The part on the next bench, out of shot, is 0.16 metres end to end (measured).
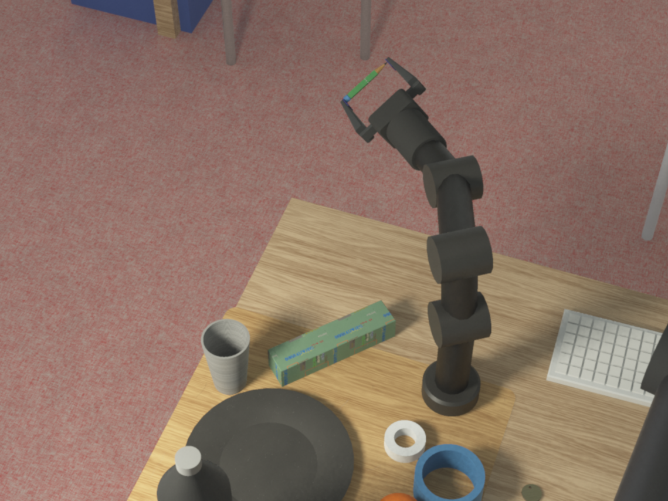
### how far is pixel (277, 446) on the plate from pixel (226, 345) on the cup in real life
I get 0.17 metres.

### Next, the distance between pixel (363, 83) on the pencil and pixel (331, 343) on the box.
roughly 0.42 metres

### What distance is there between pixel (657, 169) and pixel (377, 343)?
Looks like 1.69 metres.

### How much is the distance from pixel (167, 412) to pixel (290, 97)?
My estimate is 1.05 metres.

